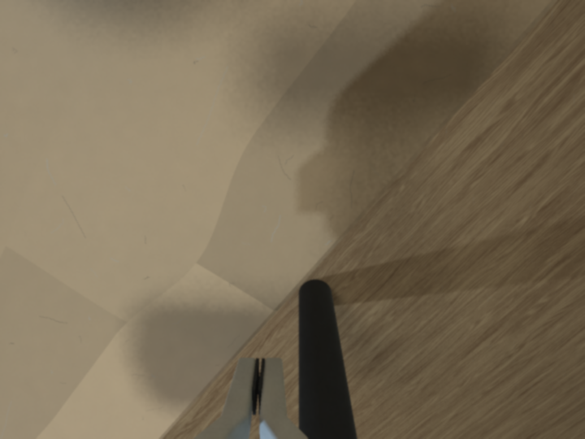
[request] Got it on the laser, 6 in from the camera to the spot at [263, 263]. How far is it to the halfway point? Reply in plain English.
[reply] It works out to 3 in.
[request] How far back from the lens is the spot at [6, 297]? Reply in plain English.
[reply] The z-distance from the camera to the spot at [6, 297] is 6 in.
